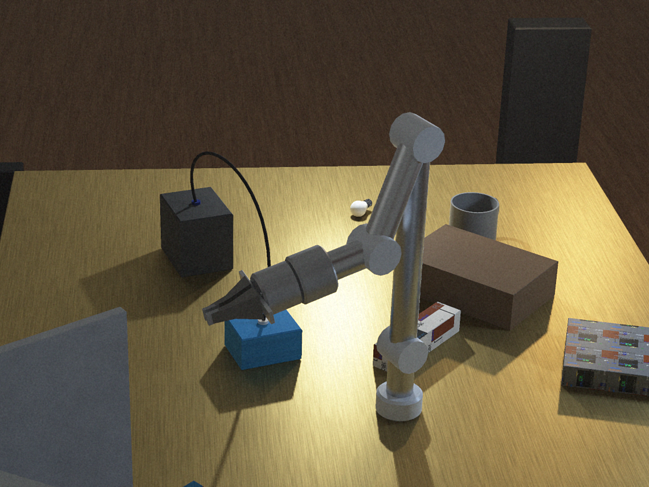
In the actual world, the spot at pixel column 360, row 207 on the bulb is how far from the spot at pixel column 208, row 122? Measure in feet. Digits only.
8.8

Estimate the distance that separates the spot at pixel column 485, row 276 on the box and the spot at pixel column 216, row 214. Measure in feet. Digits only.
1.6

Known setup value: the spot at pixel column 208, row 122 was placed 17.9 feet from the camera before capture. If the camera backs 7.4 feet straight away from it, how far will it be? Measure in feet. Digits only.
25.3

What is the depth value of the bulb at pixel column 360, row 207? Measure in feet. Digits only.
9.4

